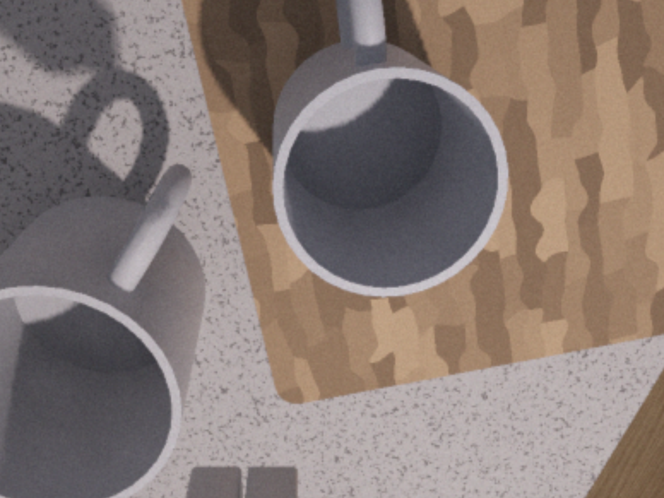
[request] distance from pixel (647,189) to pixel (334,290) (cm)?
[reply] 14.3 cm
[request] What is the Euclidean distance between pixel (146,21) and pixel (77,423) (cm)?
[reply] 16.2 cm
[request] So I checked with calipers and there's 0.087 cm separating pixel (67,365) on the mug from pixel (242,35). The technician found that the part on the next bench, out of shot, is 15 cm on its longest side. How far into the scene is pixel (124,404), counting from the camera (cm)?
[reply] 31.3 cm
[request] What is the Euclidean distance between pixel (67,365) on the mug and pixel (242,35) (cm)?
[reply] That 0.087 cm doesn't fit this picture. I'd estimate 16.4 cm.
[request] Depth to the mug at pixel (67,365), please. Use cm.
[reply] 33.5 cm
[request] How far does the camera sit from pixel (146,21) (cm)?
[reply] 29.3 cm
